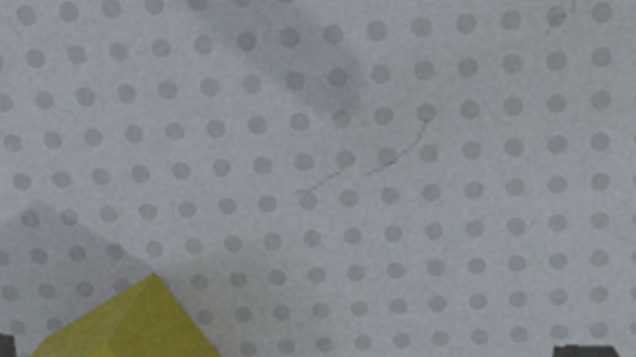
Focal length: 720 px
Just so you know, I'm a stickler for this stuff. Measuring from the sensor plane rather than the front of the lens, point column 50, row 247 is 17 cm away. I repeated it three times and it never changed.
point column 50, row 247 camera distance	17 cm.
